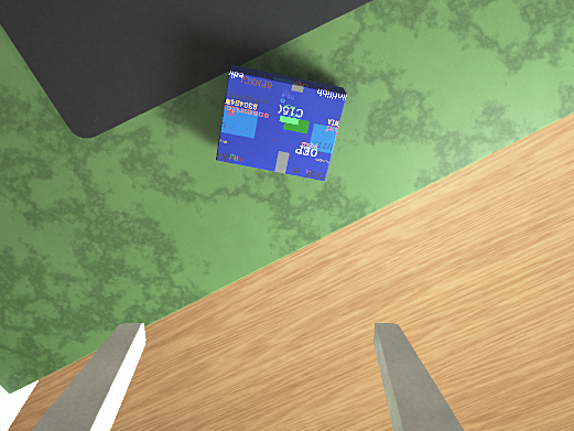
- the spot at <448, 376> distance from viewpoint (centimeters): 168.6
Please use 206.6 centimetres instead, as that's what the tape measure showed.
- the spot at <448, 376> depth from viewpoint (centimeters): 206.6
